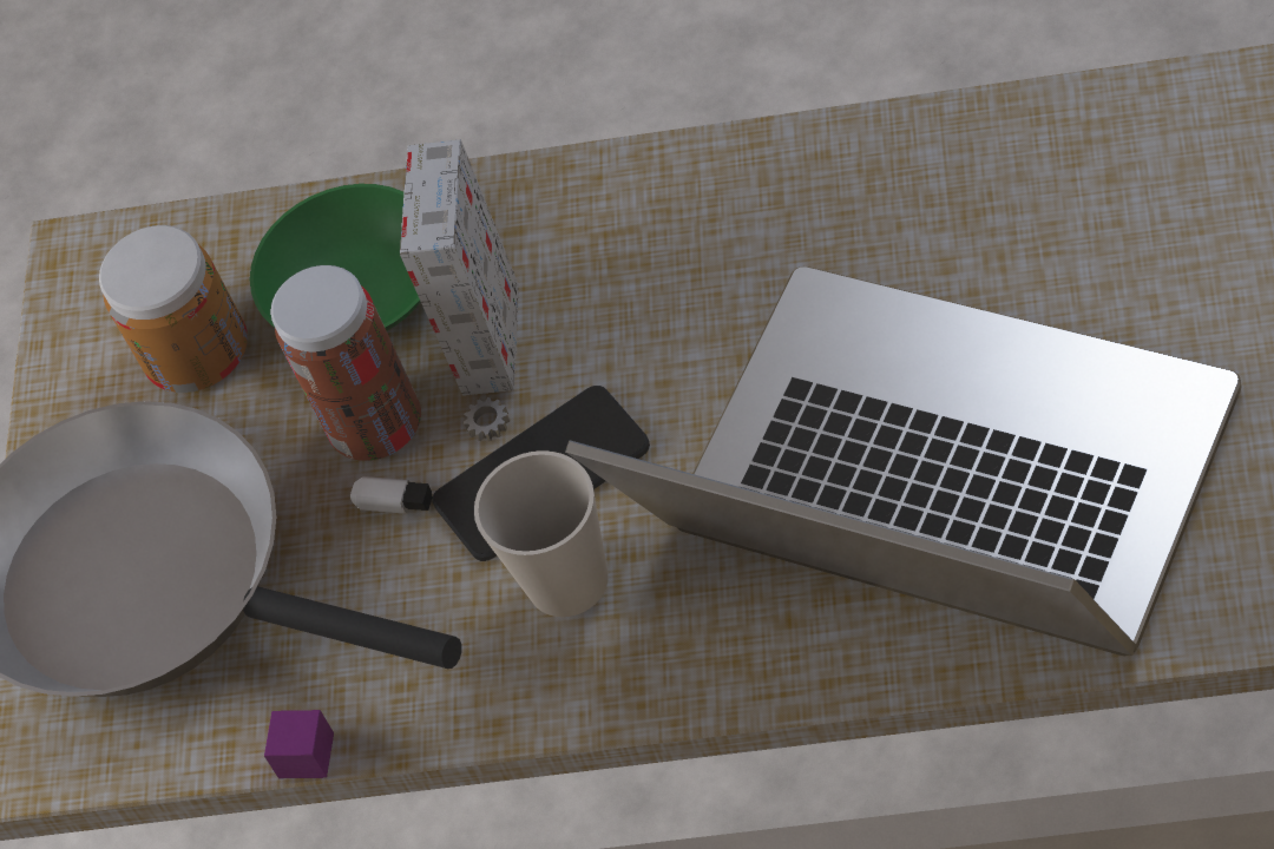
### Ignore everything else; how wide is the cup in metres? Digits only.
0.12

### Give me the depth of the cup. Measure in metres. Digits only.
2.13

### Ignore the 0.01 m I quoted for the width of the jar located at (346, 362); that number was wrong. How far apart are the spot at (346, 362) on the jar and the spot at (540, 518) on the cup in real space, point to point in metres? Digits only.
0.17

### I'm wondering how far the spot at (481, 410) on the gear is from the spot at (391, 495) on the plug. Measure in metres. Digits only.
0.1

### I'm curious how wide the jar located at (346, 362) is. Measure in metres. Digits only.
0.07

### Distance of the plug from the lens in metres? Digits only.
2.19

